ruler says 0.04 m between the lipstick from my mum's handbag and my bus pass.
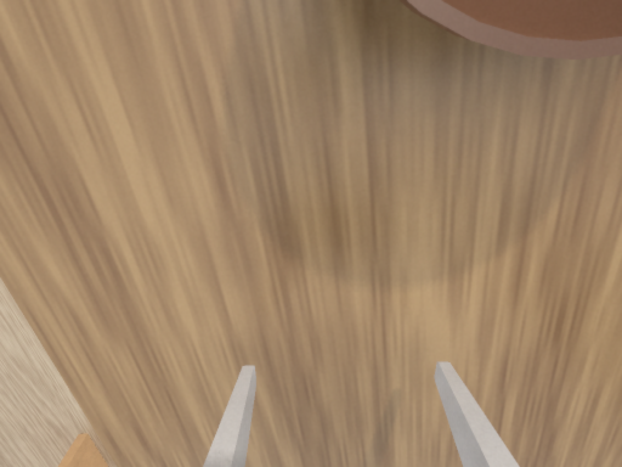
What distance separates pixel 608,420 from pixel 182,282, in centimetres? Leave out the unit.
21.7
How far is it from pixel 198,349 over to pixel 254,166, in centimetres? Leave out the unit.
9
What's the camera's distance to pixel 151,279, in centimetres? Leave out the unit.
14
